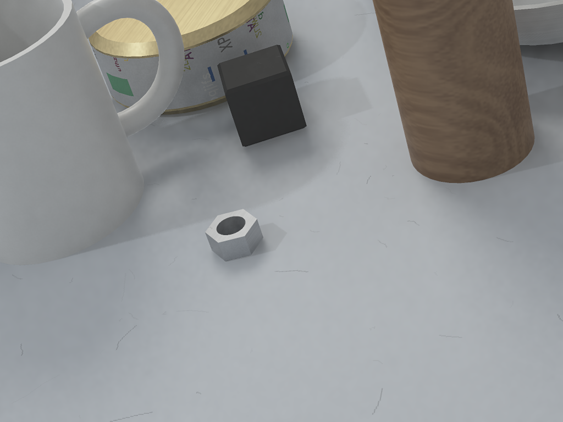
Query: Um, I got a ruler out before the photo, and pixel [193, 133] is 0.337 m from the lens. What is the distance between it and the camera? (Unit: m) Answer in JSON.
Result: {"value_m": 0.337}
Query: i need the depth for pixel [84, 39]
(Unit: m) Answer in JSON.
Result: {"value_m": 0.295}
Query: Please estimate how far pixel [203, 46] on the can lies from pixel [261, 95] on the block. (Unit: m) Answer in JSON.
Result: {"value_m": 0.03}
